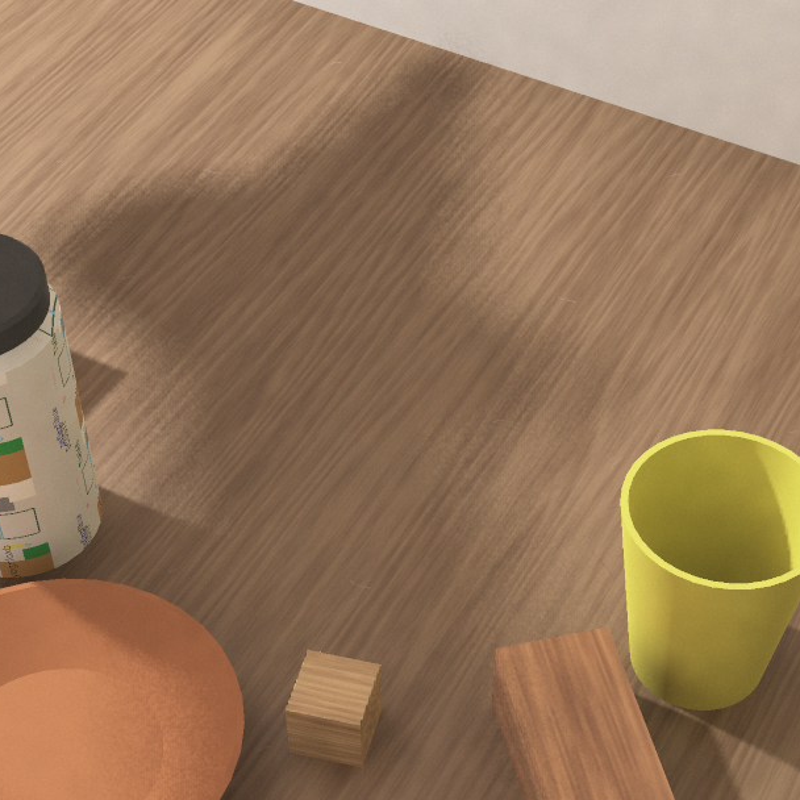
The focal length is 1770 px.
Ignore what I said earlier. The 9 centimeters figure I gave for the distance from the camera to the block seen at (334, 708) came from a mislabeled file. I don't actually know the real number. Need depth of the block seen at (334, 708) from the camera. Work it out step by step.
Real size ~ 3.7 cm
Endpoints: (290, 698), (378, 717)
Apparent size = sqrt((378 - 290)**2 + (717 - 698)**2) = 90 px
Depth = focal length * real size / apparent size = 1770 * 3.7 / 90 = 72.8 cm
